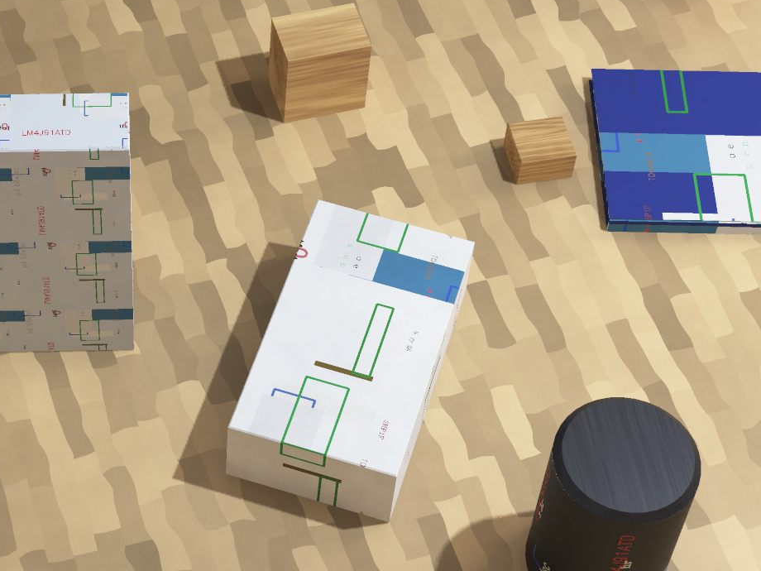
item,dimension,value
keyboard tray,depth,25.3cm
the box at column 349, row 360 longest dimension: 17.1cm
